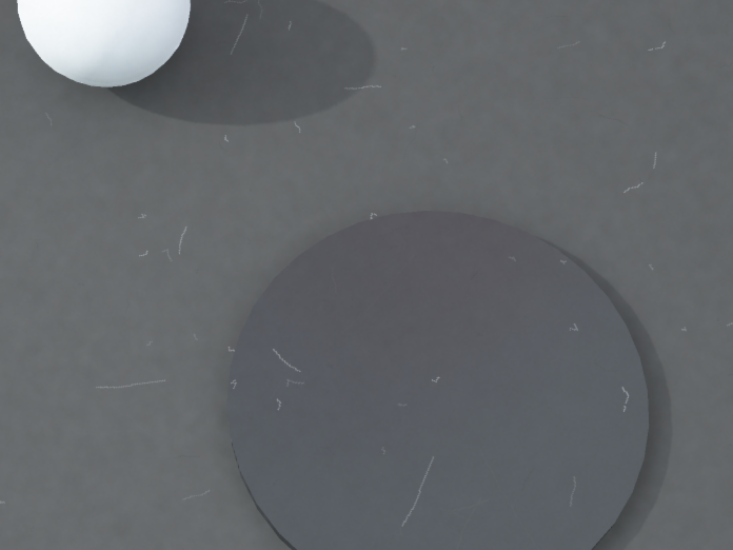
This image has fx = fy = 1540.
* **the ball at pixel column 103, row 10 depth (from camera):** 36 cm
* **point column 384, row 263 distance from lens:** 38 cm
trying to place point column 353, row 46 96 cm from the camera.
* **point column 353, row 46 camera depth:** 41 cm
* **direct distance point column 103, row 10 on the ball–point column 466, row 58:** 10 cm
